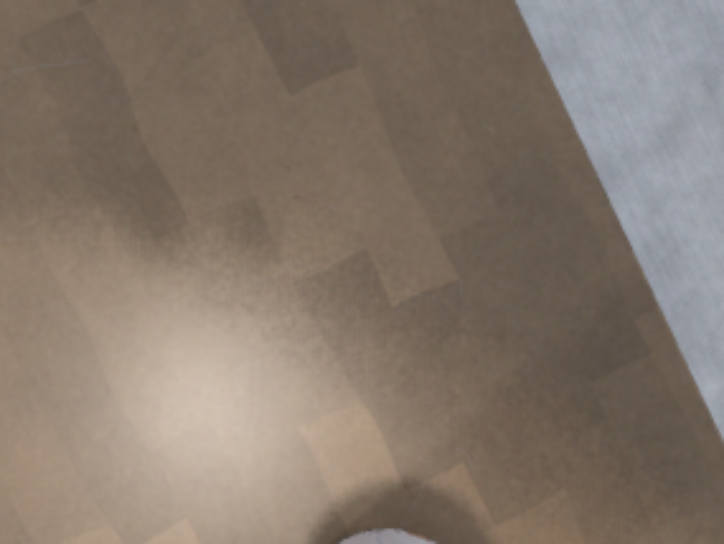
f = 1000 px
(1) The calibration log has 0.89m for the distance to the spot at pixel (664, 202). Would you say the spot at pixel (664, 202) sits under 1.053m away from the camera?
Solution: yes
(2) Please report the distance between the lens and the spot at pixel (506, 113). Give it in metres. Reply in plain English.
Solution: The depth is 0.292m.
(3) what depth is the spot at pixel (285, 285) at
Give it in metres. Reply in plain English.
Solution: 0.283m from the camera.
